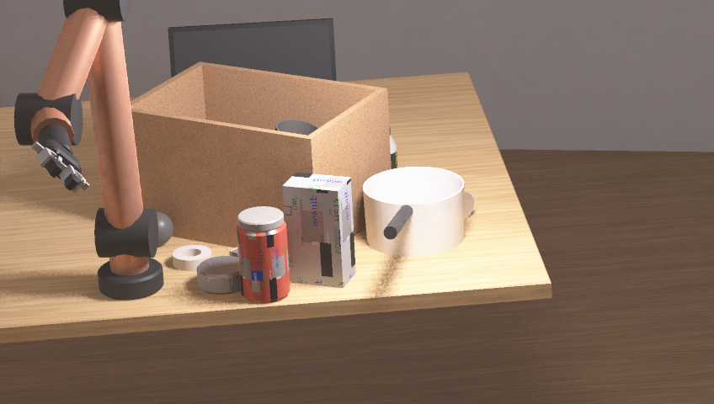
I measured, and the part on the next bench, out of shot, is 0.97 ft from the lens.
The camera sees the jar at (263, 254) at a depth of 13.3 ft.
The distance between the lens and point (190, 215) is 14.2 ft.
